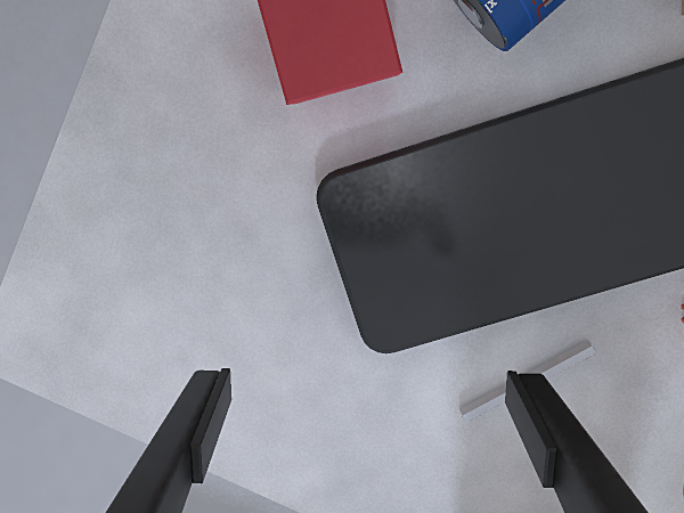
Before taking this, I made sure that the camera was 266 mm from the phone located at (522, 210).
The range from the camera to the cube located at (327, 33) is 224 mm.
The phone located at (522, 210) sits 266 mm from the camera.
